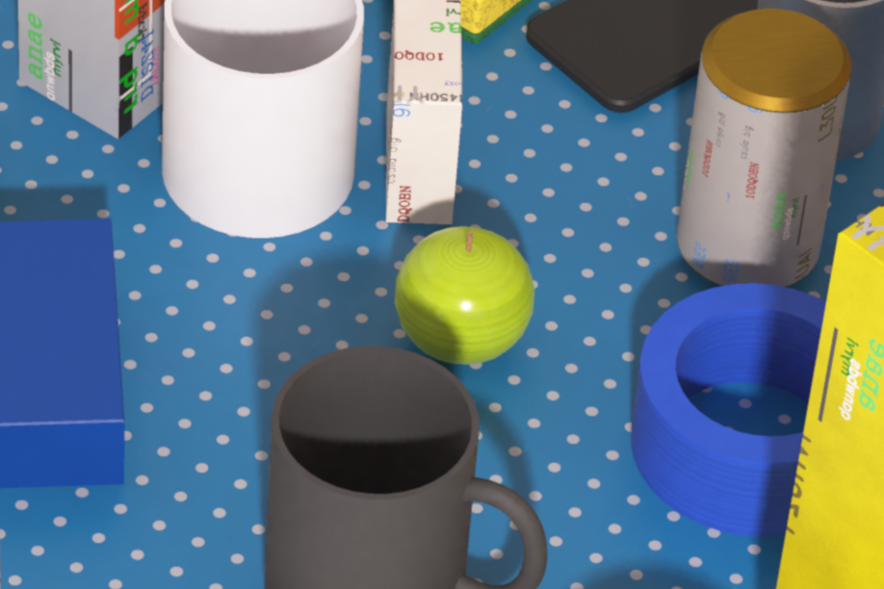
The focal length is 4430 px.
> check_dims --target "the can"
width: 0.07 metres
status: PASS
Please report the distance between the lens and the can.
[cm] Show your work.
True span ≈ 7.0 cm, as given
Edges: (689, 139), (835, 159)
Span in pixels = √((835 - 689)² + (159 - 139)²) = 147 px
Distance from the camera = focal length · true span / span in pixels = 4430 · 7.0 / 147 = 211.0 cm
